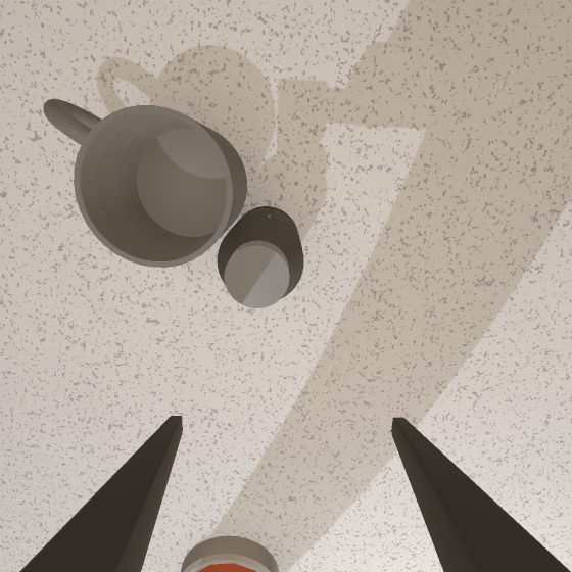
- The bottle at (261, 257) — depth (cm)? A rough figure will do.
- About 18 cm
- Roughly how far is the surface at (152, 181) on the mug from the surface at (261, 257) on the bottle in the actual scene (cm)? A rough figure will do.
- About 13 cm
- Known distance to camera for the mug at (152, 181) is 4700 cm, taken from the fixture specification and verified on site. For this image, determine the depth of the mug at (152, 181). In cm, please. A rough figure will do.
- It looks closer to 26 cm, so I'd double-check that 4700 cm.
